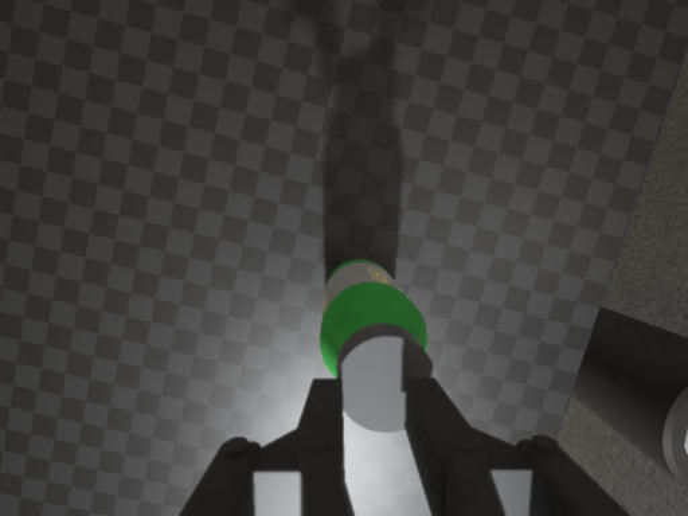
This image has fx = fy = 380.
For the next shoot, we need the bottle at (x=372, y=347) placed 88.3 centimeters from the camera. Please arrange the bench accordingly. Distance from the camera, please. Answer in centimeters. 11.2
